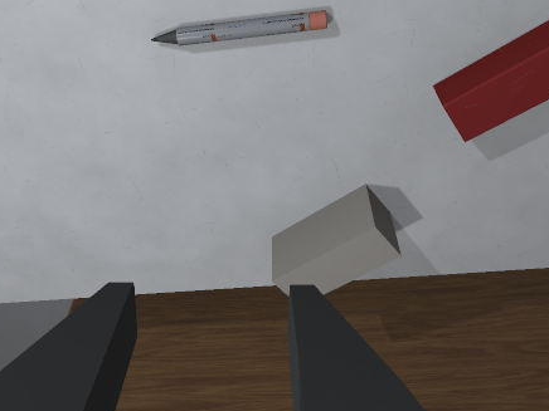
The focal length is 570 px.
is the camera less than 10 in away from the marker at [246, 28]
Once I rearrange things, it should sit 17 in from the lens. No.
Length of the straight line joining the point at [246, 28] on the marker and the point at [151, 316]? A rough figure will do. 23 in.
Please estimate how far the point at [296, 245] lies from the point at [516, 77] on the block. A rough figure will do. 9 in.
